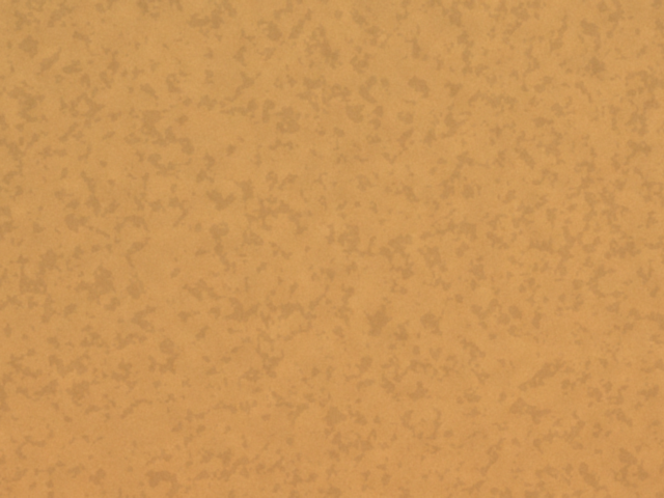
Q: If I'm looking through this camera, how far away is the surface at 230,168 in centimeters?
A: Roughly 28.8 centimetres.
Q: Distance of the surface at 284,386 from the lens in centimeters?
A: Roughly 29.6 centimetres.
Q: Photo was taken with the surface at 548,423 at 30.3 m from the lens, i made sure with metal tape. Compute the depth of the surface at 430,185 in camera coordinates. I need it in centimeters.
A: Roughly 29.3 centimetres.
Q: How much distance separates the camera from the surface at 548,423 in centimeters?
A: That 30.3 m doesn't fit this picture. I'd estimate 30.3 centimetres.
